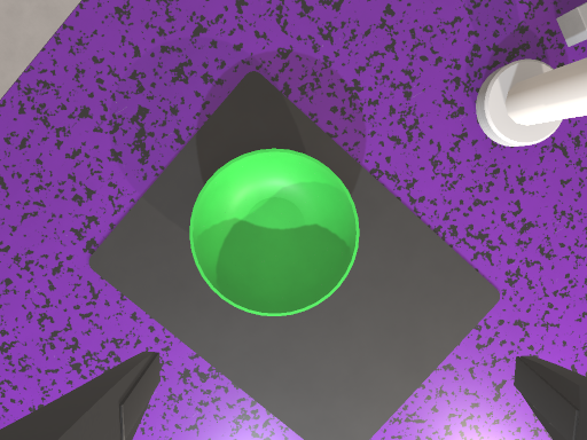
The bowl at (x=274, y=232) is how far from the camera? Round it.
~47 cm

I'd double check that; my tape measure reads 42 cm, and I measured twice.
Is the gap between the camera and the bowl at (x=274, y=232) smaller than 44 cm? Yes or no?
yes

